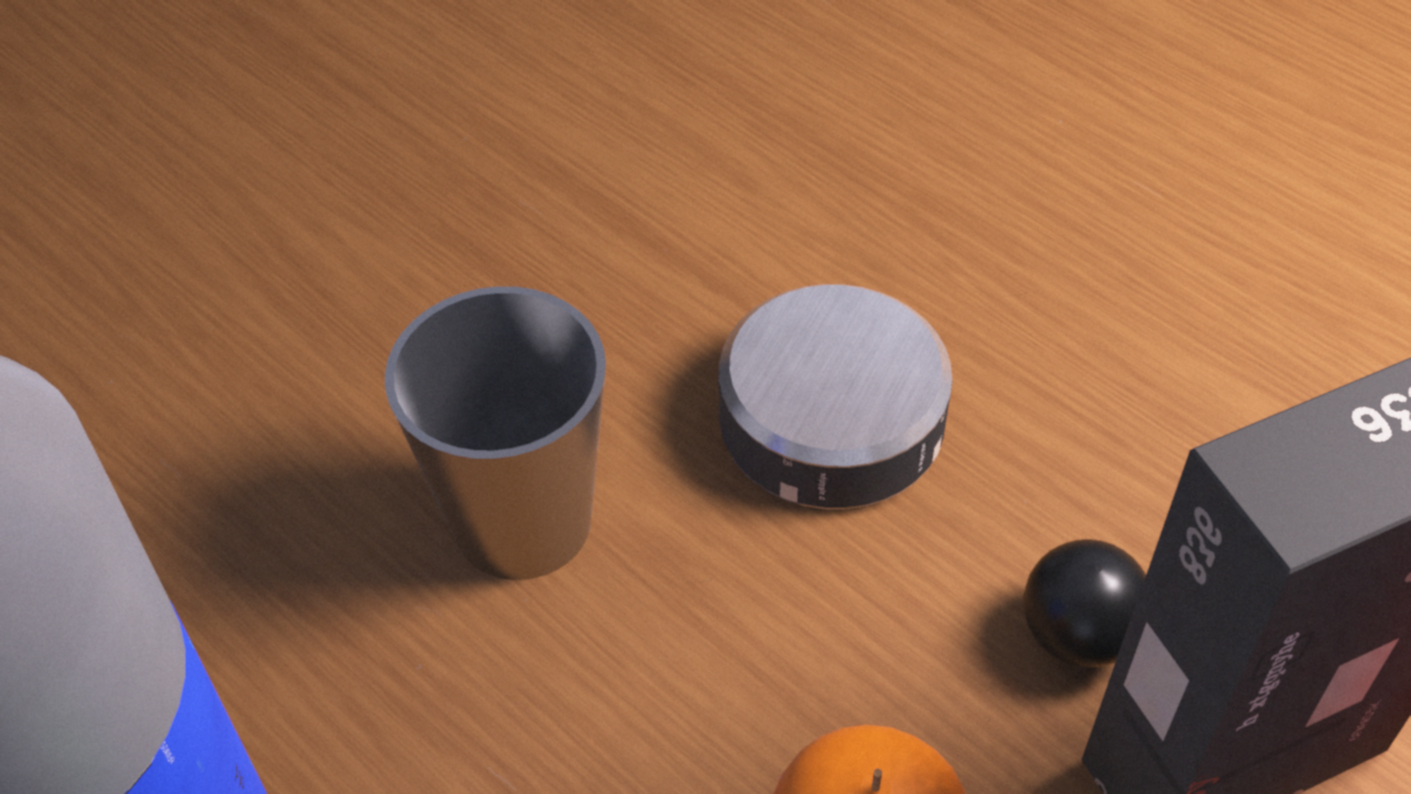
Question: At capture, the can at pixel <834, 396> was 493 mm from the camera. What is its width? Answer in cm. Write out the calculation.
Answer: Depth ≈ 49.3 cm (from the question)
Endpoints: (719, 396), (949, 396)
Size in the image = 949 - 719 = 230 px
Focal length ≈ 1720 px
Real size = depth * size in the image / focal length = 49.3 * 230 / 1720 = 6.6 cm
